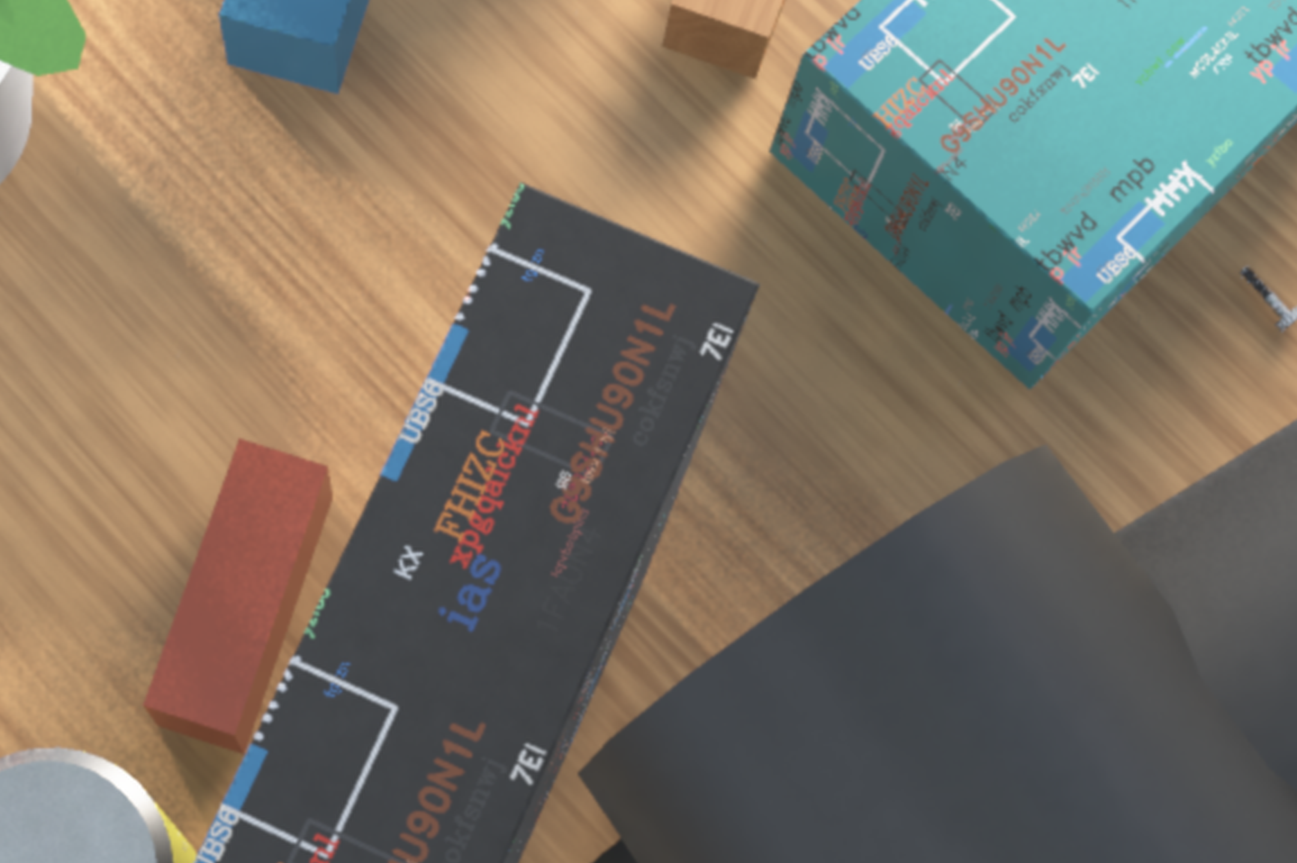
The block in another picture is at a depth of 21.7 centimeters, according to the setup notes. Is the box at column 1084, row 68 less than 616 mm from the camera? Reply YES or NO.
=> NO
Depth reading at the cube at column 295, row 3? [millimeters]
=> 789
